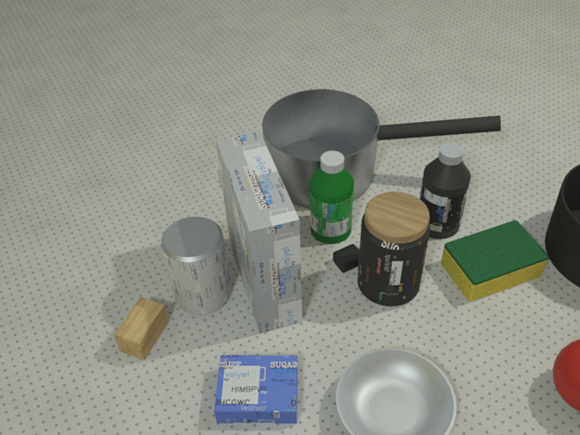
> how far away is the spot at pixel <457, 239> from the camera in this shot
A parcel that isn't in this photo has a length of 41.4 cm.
85.9 cm
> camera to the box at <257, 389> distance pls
72.8 cm
